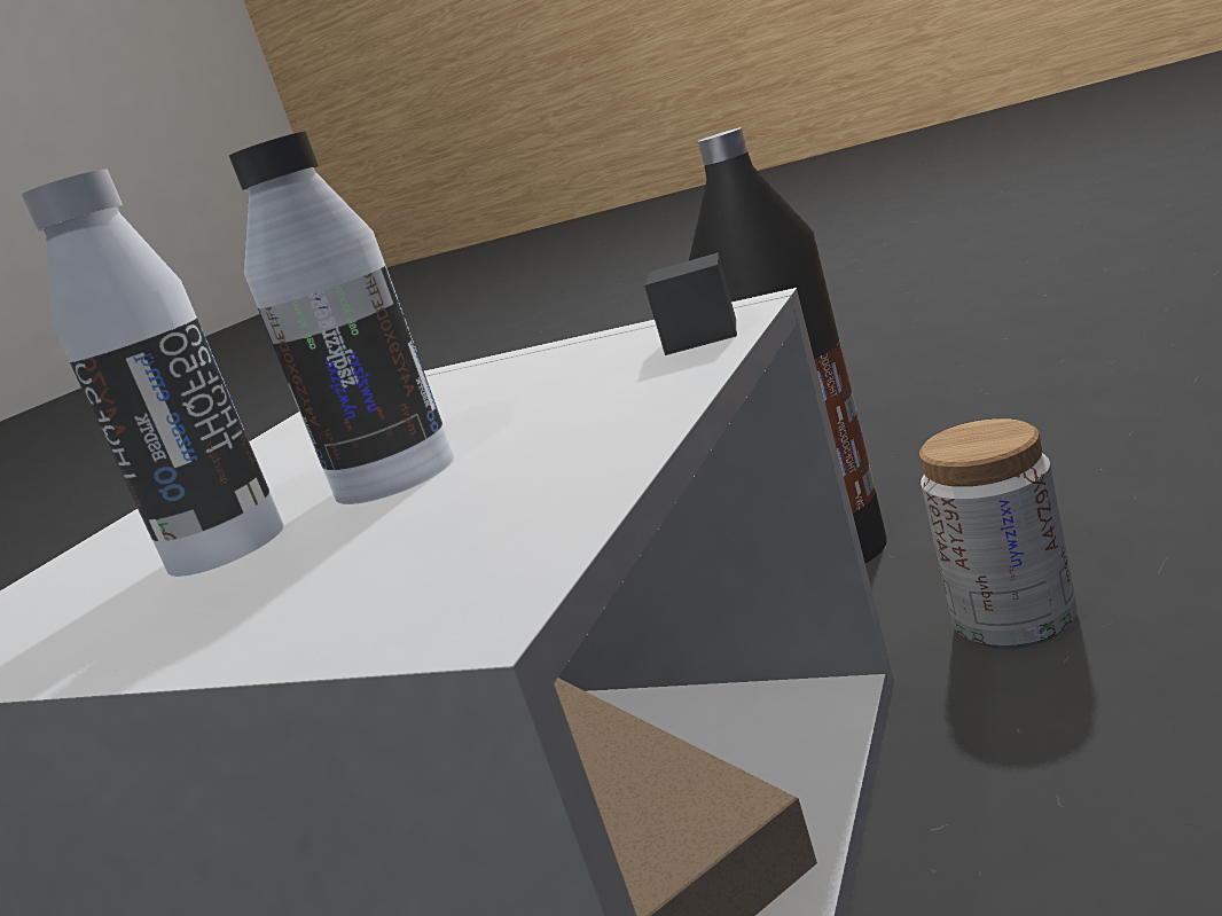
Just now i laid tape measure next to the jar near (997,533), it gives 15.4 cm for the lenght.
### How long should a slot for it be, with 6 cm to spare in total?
21.4 cm

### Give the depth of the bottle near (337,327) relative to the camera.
47.4 cm

